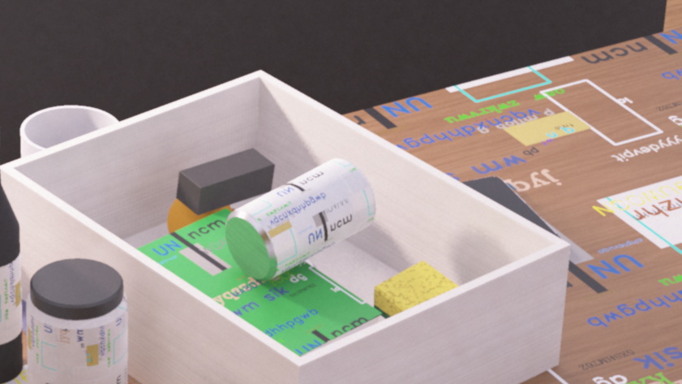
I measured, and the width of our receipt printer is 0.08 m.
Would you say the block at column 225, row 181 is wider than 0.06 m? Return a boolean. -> false
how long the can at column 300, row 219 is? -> 0.13 m
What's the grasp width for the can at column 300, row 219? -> 0.06 m
